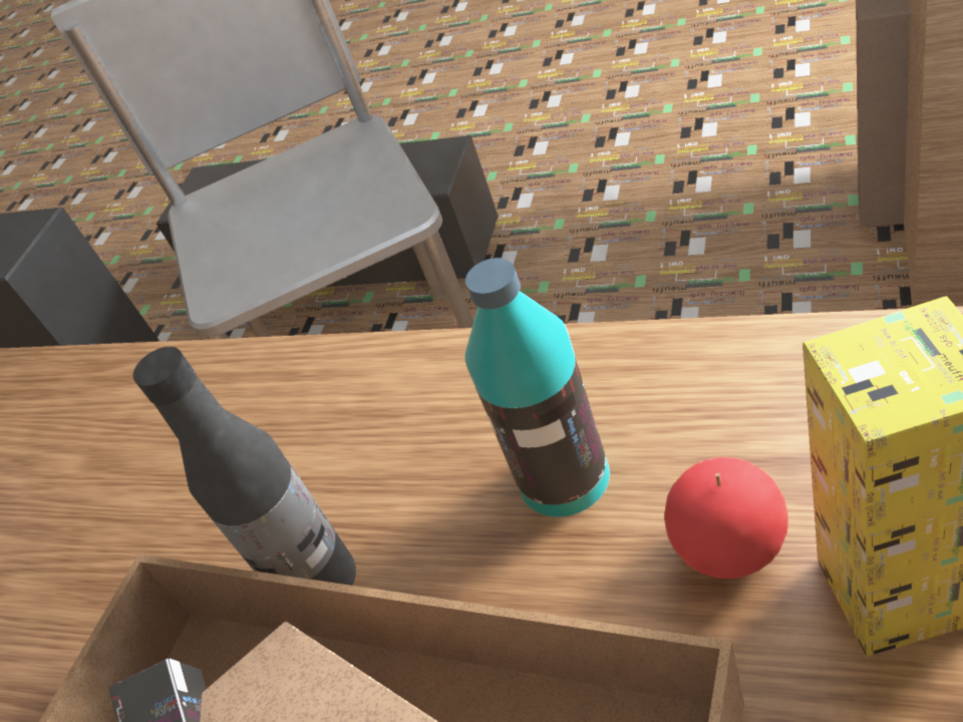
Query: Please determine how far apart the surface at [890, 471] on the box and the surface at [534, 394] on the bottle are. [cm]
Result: About 21.9 cm, straight-line.
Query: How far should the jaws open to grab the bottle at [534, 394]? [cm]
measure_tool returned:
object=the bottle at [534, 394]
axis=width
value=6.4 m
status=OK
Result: I think there's been a mix-up: it looks like 6.4 cm, not 6.4 m.
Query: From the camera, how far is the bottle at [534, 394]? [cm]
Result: The depth is 59.5 cm.
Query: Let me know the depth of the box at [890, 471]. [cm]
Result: The camera is 44 cm from the box at [890, 471].
